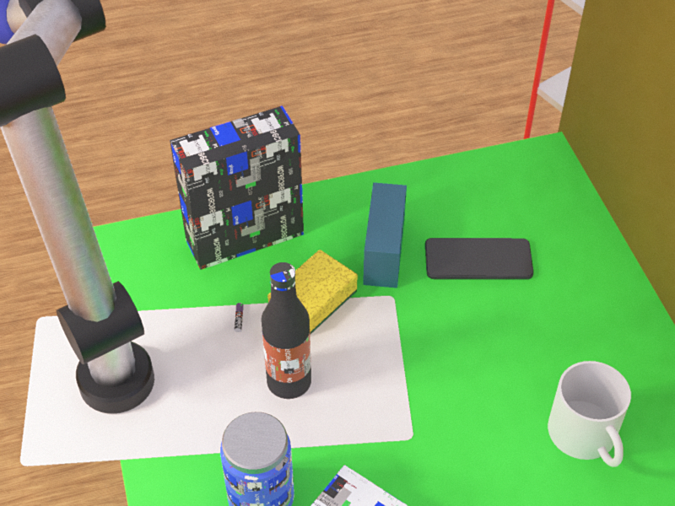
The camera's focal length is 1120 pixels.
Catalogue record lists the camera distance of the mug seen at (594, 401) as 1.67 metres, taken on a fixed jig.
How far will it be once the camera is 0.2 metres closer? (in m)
1.47 metres
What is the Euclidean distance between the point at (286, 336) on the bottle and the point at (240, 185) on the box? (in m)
about 0.29 metres
